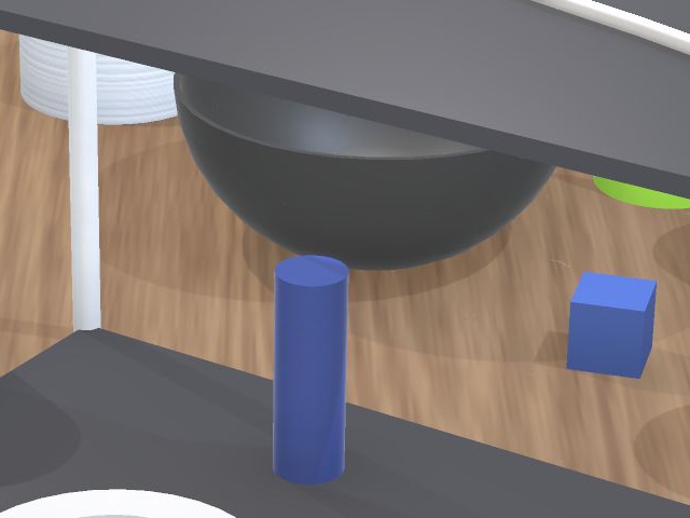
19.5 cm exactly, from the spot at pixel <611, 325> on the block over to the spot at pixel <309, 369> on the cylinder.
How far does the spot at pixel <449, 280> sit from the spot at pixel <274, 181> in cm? Straight line: 11.8 cm.
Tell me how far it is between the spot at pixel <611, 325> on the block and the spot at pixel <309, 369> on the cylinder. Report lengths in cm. I get 19.5 cm.
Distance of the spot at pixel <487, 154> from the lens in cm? The camera is 141 cm from the spot at pixel <487, 154>.
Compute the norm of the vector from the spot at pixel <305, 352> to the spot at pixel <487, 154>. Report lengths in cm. I get 21.6 cm.
